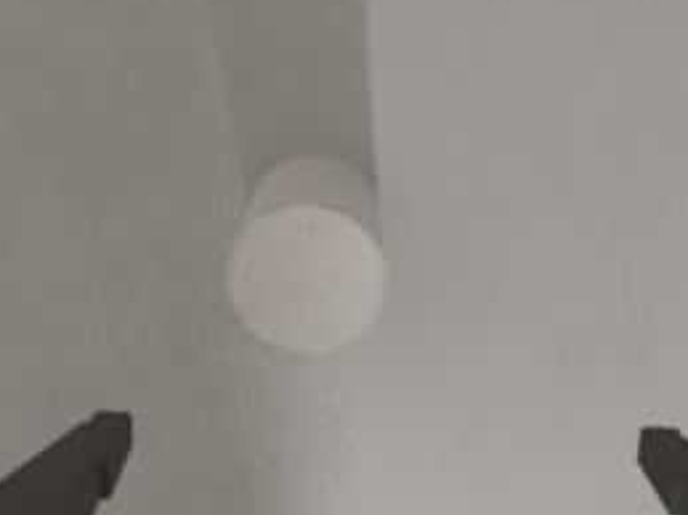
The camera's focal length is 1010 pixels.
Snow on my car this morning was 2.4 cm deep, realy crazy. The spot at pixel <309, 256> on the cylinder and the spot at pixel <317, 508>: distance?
About 10.9 cm.
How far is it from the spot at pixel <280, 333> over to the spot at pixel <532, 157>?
About 9 cm.
